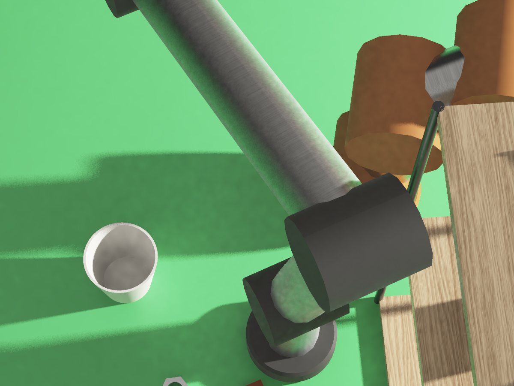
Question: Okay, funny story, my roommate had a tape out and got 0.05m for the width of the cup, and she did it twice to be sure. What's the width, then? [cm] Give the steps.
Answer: Actual size = 5.0 cm, as given
Answer: 5.0 cm
